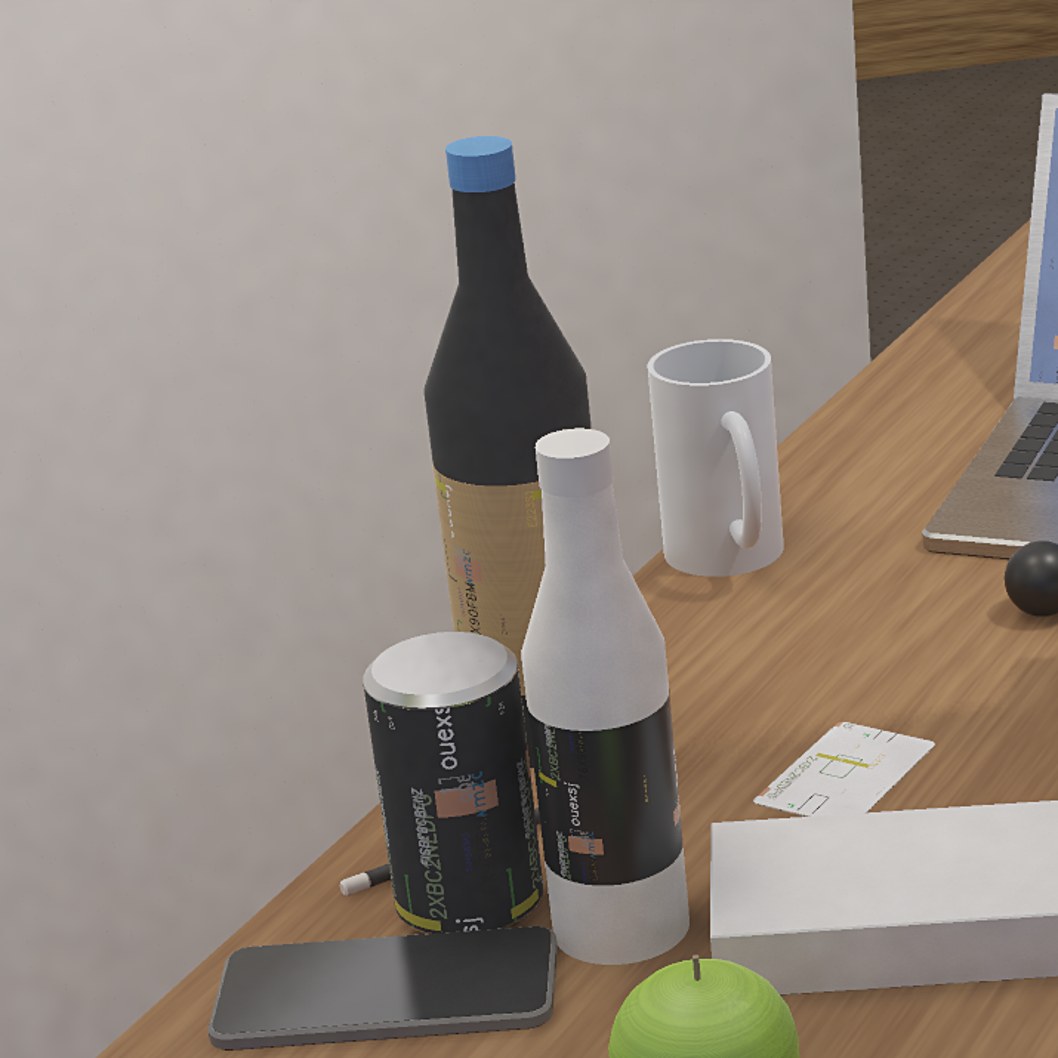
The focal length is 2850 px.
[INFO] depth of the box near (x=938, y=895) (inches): 47.4
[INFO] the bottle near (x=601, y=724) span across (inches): 2.3
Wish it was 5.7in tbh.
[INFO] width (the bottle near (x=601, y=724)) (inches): 2.3
